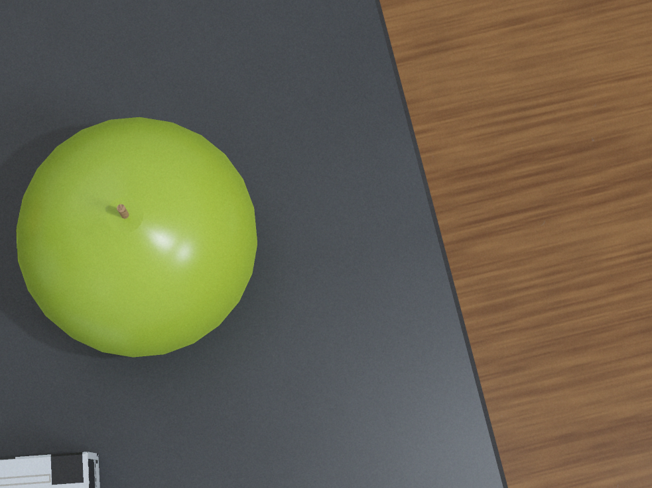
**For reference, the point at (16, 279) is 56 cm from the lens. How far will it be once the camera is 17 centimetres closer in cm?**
39 centimetres

